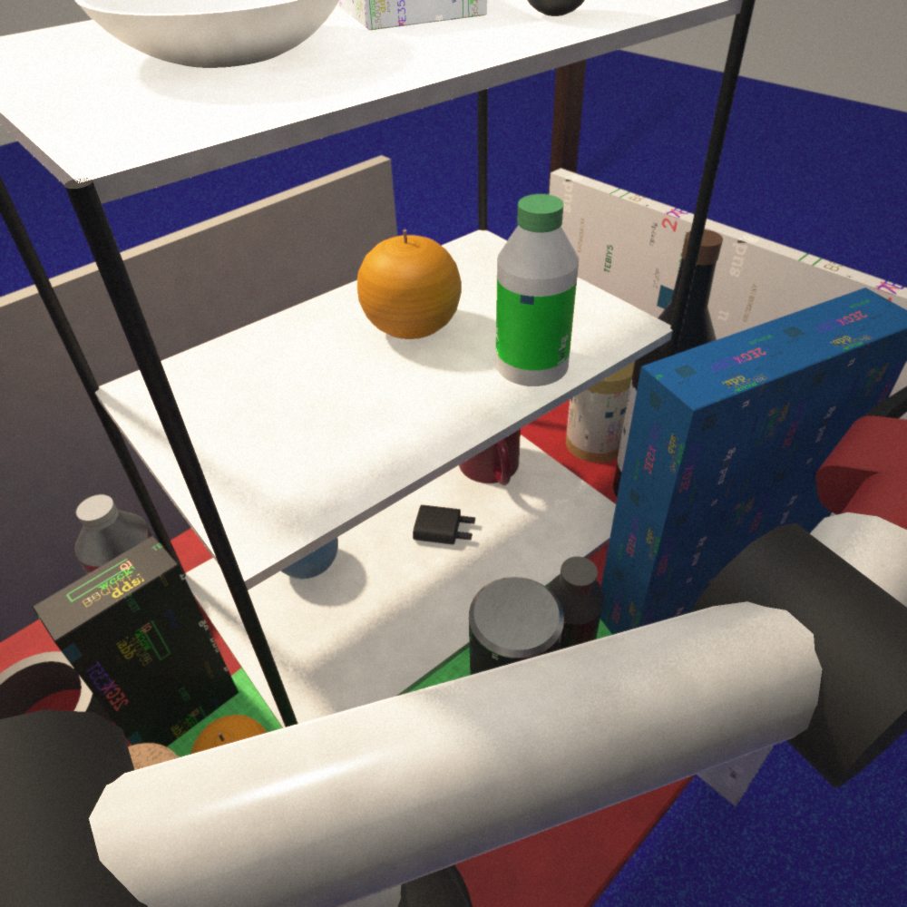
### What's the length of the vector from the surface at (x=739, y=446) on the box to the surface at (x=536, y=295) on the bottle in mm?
177

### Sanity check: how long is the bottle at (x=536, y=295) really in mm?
136

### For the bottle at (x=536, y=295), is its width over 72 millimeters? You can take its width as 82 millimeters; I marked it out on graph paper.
Yes

